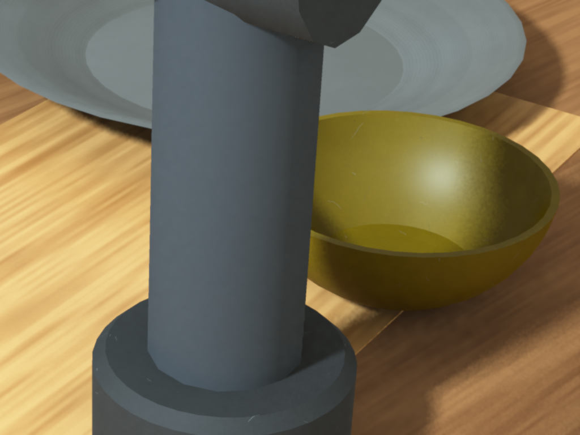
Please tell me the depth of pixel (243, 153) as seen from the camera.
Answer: 0.461 m.
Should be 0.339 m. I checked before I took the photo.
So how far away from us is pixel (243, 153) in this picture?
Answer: 0.339 m.
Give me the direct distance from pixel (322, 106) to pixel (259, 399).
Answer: 0.2 m.
